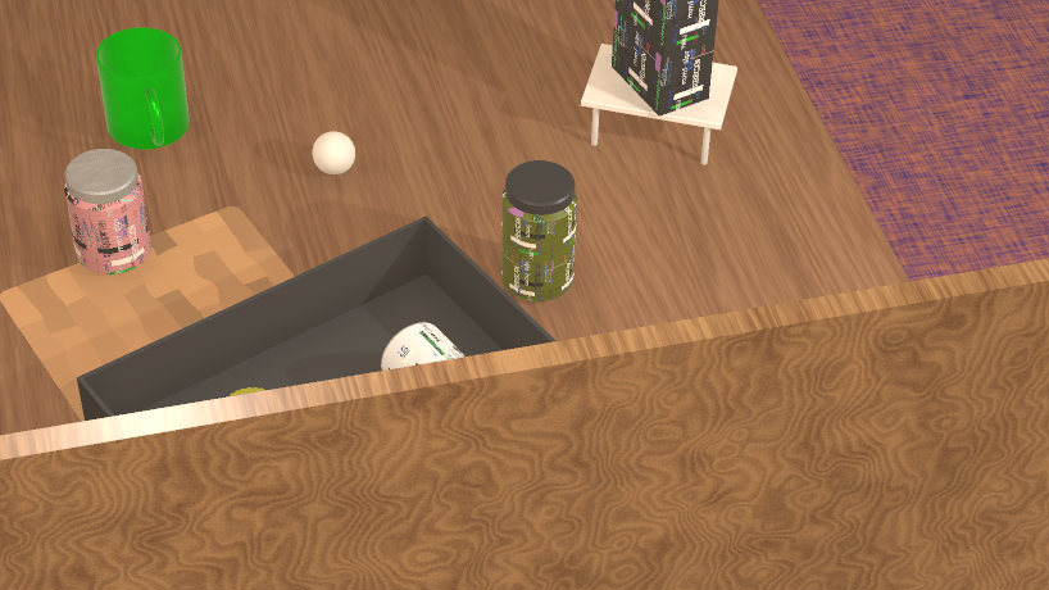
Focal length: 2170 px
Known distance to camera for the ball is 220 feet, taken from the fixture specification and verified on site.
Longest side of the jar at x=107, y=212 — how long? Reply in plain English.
Roughly 0.4 feet.

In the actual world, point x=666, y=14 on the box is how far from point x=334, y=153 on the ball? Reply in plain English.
Around 1.2 feet, point to point.

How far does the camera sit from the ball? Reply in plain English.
I think there's been a mix-up: it looks like 7.3 feet, not 220 feet.

